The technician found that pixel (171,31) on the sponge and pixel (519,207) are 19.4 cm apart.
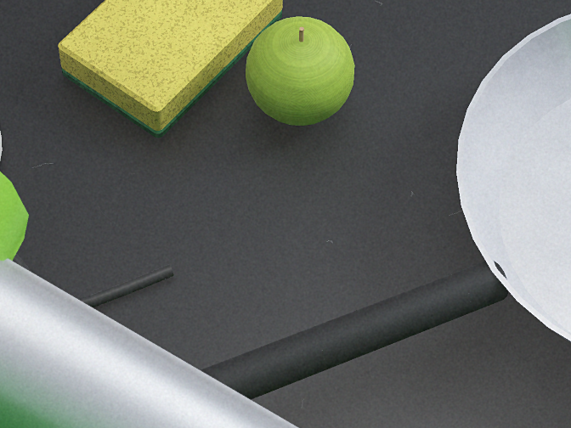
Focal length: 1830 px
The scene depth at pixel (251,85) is 89.5 cm.
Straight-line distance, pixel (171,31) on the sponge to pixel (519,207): 19.4 cm.
